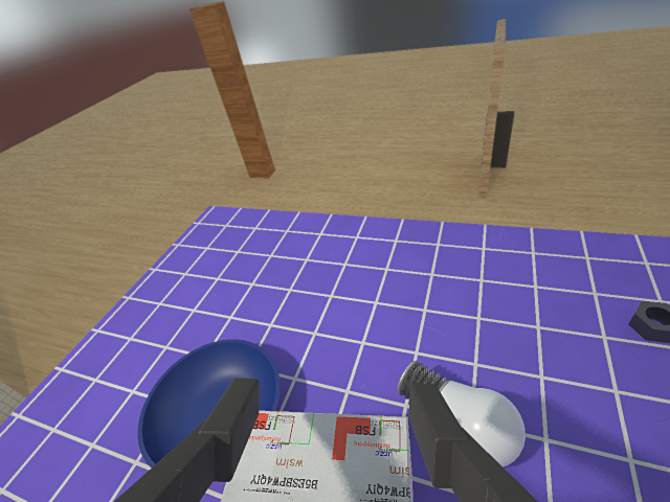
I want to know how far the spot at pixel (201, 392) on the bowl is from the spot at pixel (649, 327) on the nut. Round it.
~33 cm
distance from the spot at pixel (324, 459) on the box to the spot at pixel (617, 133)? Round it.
~266 cm
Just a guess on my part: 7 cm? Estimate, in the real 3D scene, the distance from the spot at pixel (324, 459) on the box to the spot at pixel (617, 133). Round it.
~266 cm
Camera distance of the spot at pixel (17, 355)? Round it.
~158 cm
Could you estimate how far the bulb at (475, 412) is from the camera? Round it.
~20 cm
